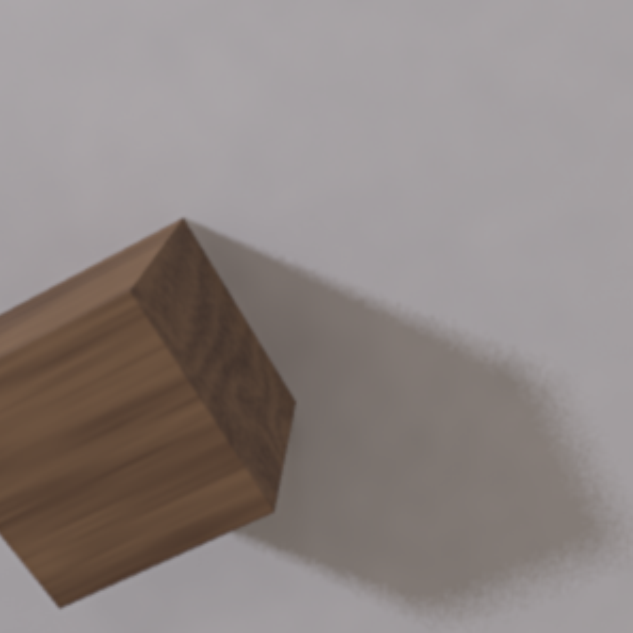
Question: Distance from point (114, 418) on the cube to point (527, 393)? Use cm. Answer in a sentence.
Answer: Measured point to point, point (114, 418) on the cube and point (527, 393) are 11.6cm apart.

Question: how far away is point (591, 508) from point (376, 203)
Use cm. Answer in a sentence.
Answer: Going straight from point (376, 203) to point (591, 508) covers 11cm.

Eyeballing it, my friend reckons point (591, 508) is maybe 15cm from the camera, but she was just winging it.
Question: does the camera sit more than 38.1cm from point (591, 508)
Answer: No

